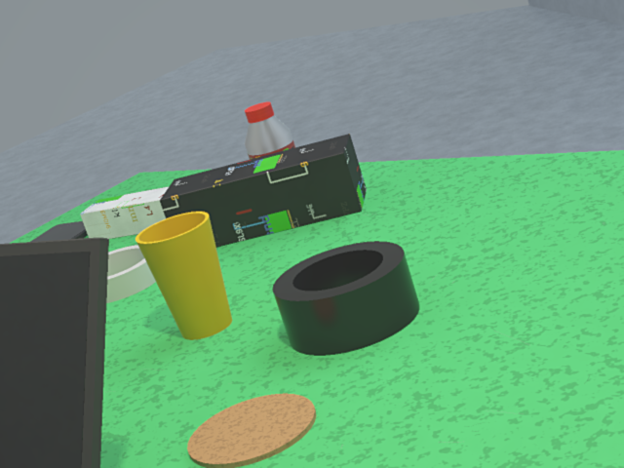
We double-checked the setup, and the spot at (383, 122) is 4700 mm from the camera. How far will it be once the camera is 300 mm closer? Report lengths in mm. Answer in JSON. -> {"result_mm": 4400}
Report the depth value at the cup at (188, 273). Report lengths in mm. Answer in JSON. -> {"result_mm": 1089}
